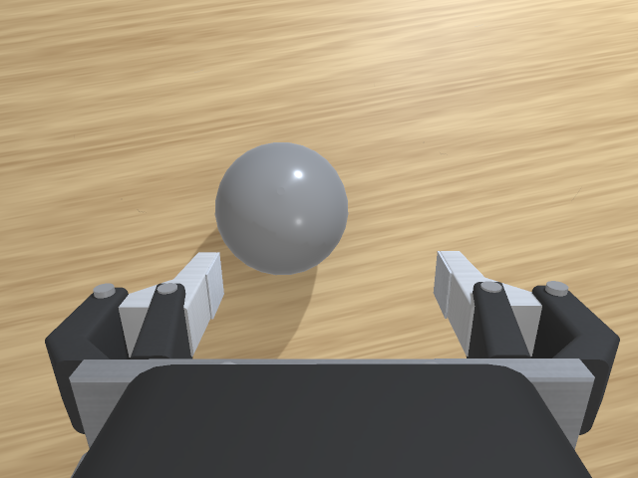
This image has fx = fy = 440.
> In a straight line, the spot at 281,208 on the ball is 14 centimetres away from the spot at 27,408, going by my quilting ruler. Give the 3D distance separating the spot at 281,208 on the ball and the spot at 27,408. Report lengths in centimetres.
14 cm
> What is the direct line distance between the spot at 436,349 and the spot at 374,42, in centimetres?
around 15.4 cm
